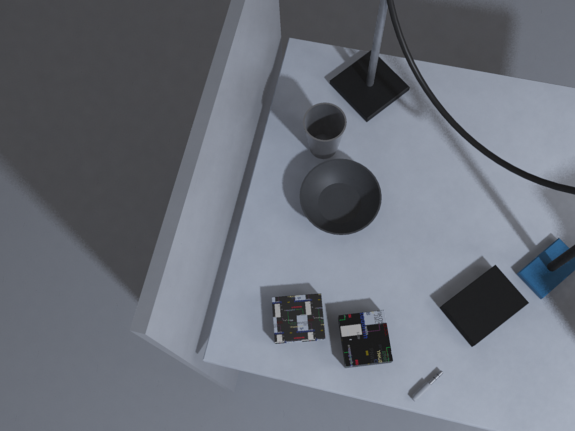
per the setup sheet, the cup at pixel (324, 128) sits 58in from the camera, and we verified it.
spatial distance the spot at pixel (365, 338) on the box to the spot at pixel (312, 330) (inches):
4.2
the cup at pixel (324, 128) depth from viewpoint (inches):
58
